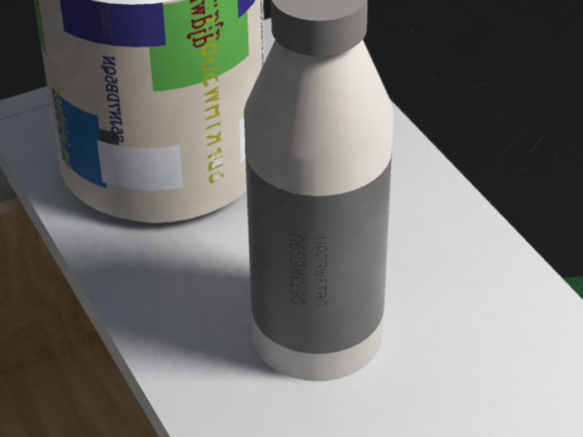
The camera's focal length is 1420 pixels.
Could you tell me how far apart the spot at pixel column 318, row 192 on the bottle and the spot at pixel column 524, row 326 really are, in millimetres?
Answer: 124 millimetres.
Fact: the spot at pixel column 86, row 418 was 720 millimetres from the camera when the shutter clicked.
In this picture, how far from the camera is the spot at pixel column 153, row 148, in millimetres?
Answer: 574 millimetres.
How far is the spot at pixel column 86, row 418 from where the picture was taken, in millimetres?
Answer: 720 millimetres.
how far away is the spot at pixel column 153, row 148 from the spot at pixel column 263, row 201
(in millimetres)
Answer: 97 millimetres.
